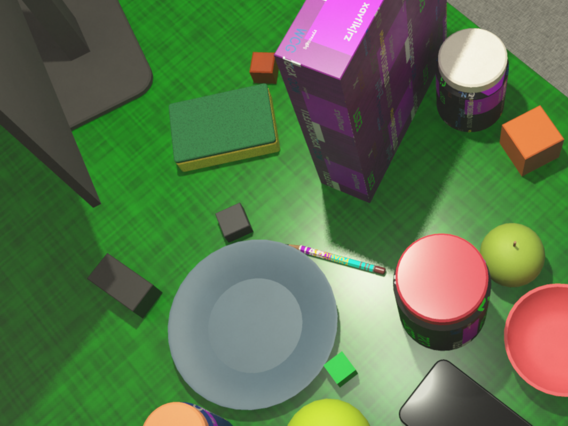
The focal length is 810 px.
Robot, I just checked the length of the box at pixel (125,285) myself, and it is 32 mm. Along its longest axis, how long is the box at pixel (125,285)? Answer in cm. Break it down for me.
Actual size = 3.2 cm (given)
Answer: 3.2 cm
